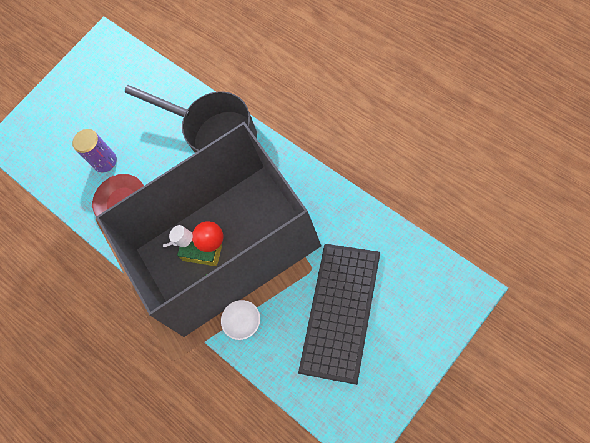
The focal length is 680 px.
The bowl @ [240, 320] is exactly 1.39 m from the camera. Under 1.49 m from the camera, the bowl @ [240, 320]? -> yes
